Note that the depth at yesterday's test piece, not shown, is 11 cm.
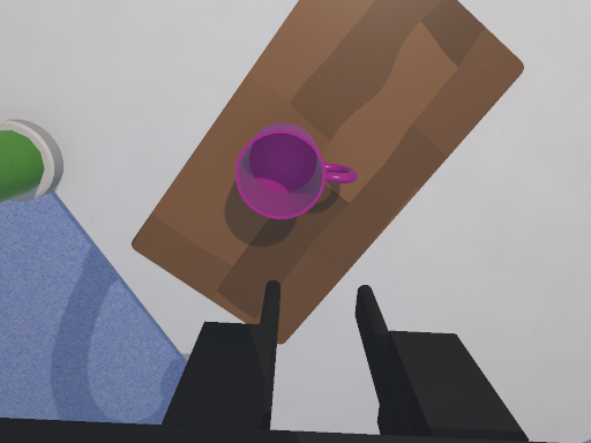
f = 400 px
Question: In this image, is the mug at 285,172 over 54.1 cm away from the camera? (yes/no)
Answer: No

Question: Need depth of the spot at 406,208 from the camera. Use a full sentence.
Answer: Measured from the camera, the spot at 406,208 is 48.2 cm away.

